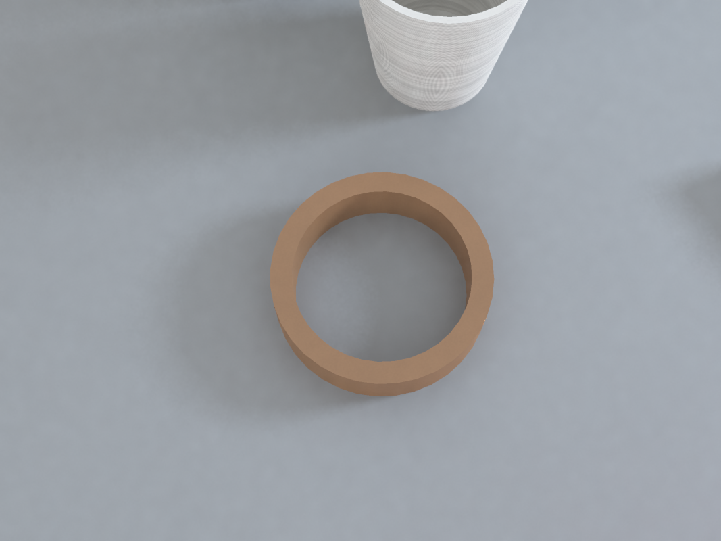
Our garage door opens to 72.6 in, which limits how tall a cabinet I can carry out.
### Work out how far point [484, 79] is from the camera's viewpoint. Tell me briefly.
Estimated at 17.7 in.

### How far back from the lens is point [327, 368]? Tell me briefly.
Roughly 15.6 in from the viewpoint.

